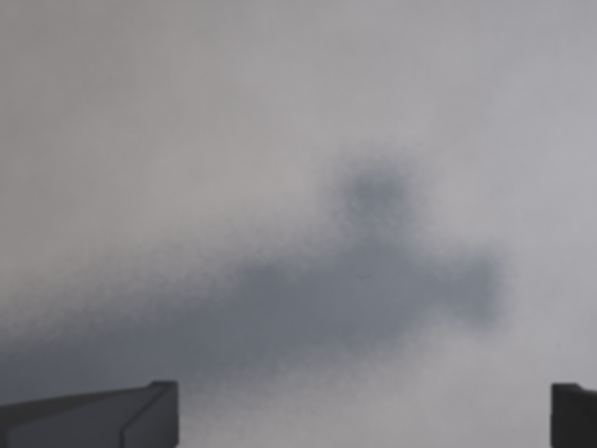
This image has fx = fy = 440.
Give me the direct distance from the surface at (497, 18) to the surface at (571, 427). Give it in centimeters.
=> ~22.1 cm
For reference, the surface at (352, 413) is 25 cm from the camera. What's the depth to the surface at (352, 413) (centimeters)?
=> 25 cm
